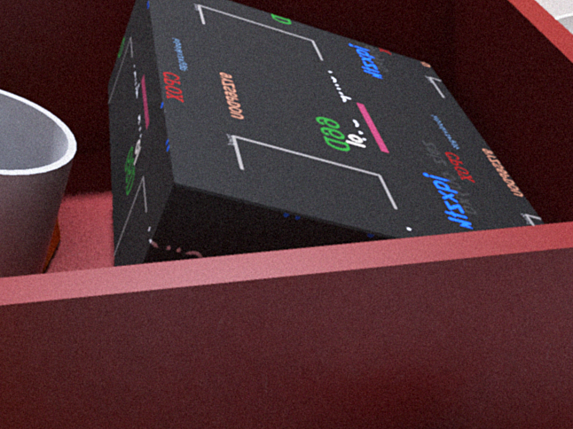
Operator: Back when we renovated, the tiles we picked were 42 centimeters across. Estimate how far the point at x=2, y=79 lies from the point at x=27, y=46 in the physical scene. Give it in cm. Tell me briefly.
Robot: Straight-line distance, the point at x=27, y=46 to the point at x=2, y=79: 2.6 cm.
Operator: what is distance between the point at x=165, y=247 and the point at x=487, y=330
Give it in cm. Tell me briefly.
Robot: Taking depth into account, the point at x=165, y=247 and the point at x=487, y=330 are 11.3 cm apart.
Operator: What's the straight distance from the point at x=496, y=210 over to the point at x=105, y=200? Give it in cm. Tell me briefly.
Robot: Going straight from the point at x=496, y=210 to the point at x=105, y=200 covers 23.4 cm.
